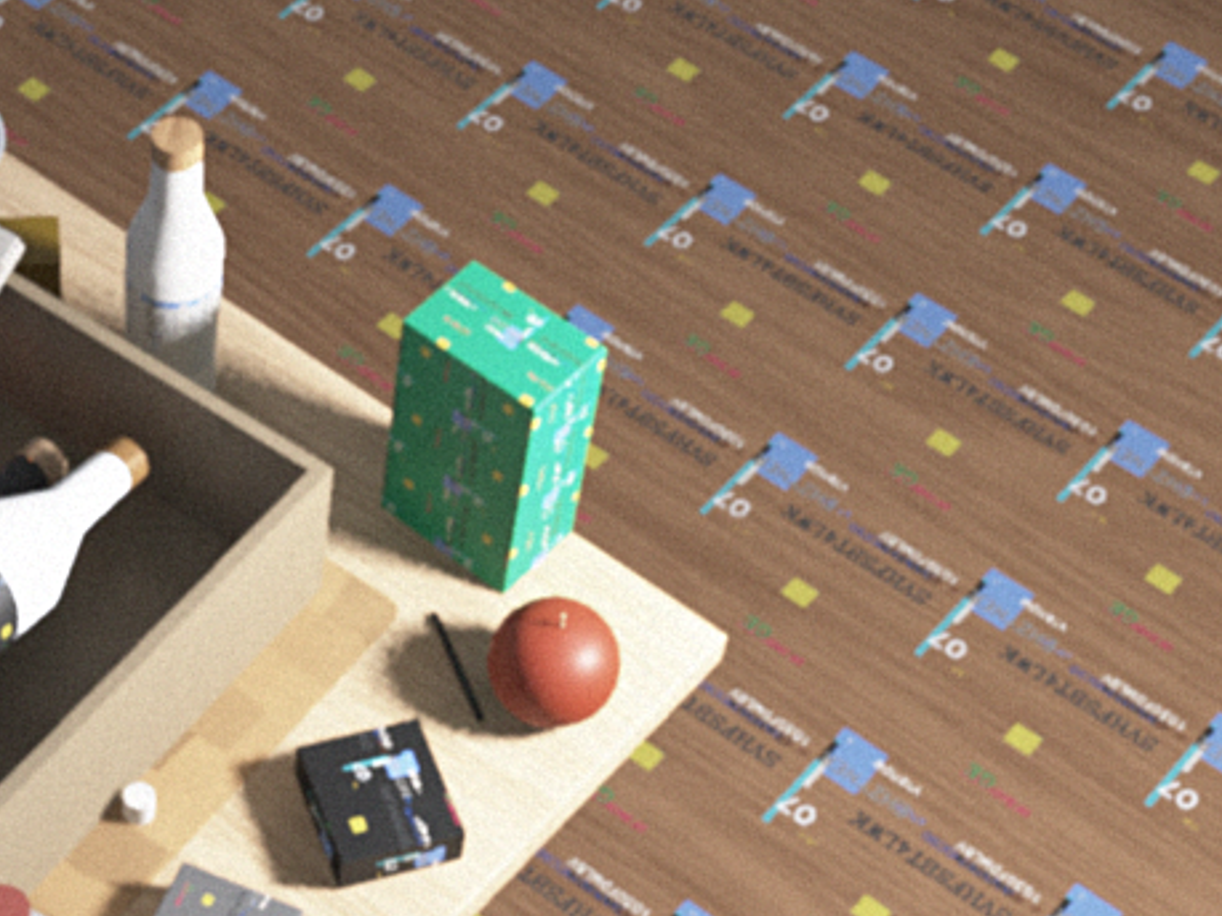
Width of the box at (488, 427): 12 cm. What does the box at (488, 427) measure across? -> 12 cm.
